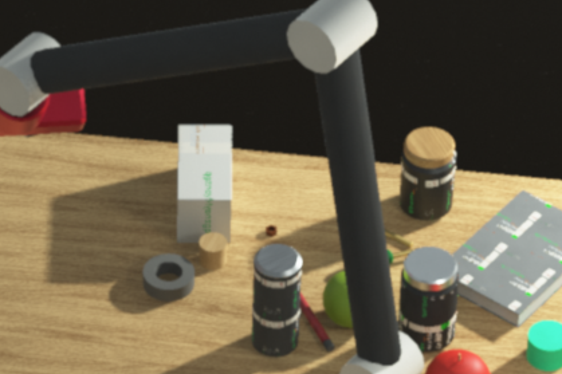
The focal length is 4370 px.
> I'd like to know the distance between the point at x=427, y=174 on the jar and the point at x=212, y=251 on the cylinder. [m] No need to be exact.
It comes to 0.3 m.
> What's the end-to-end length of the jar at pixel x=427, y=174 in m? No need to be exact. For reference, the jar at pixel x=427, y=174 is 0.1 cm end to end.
About 0.1 m, going by the photo. Is 0.1 cm a typo?
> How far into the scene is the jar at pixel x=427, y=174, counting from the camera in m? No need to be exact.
5 m or so.
